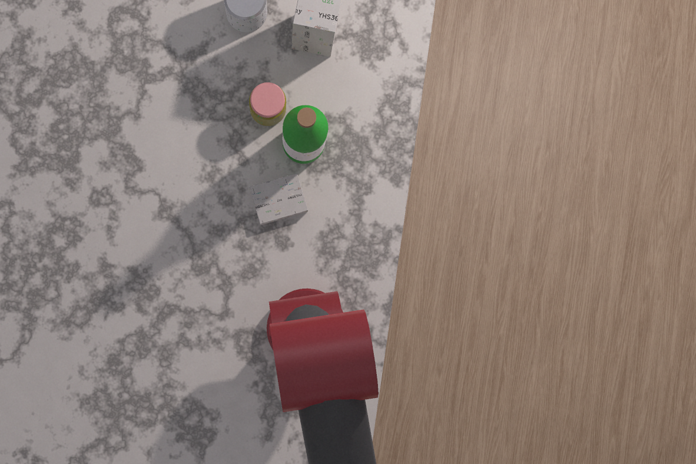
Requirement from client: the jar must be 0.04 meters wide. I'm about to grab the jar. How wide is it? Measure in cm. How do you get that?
Depth ≈ 241.2 cm
Edges: (249, 104), (285, 104)
Size in the image = 285 - 249 = 36 px
Focal length ≈ 1400 px
True size = depth × size in the image / focal length = 241.2 × 36 / 1400 = 6.2 cm
